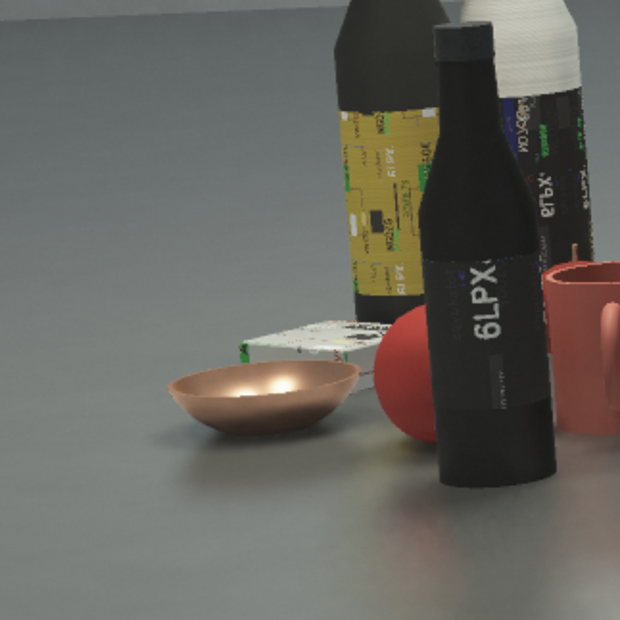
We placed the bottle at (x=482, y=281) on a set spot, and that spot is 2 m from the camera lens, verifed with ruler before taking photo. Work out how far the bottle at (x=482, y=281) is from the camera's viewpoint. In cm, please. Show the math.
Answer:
Depth = 200.0 cm (your figure)
No estimate is needed, so the answer is 200.0 cm.
